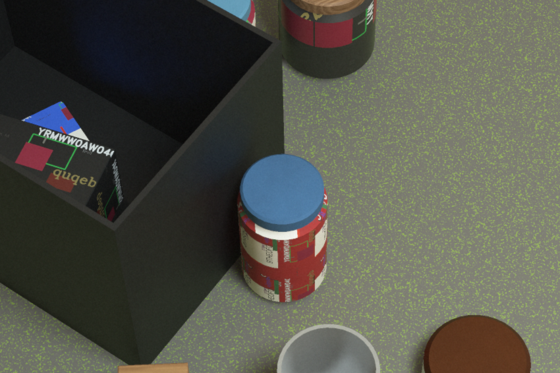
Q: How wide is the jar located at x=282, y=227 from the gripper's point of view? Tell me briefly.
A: 0.2 ft
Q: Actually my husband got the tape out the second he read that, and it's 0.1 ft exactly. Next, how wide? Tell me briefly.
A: The answer is 0.1 ft.
